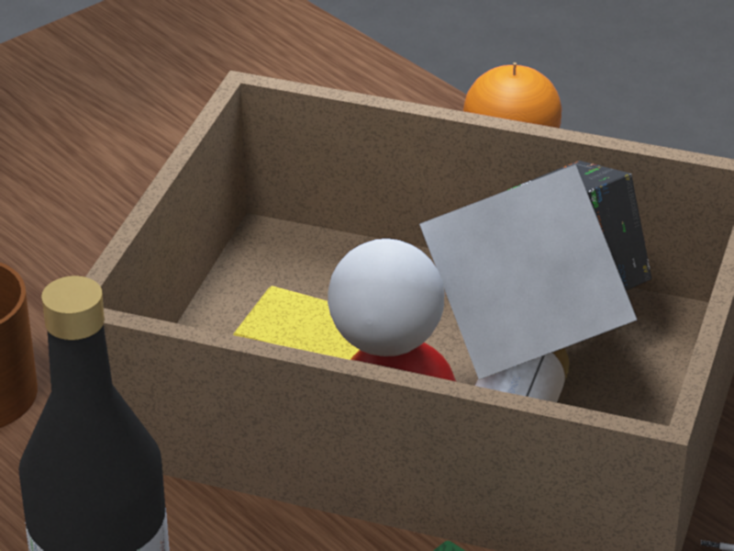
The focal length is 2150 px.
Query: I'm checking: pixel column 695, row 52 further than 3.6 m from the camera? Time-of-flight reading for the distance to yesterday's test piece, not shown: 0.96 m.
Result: No.
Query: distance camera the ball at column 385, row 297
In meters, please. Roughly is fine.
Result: 1.33 m.
